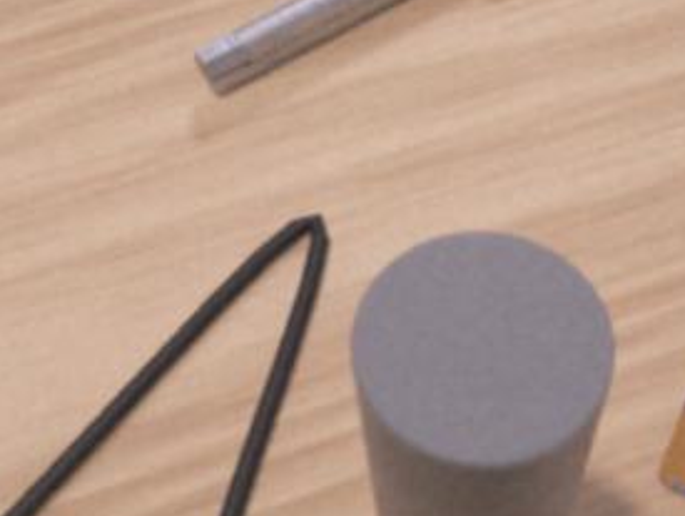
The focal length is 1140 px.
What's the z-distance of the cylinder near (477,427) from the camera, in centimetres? 12
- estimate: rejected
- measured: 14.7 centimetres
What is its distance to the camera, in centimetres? 14.7
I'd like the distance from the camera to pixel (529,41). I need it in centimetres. 32.1
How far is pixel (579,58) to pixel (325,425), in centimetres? 12.7
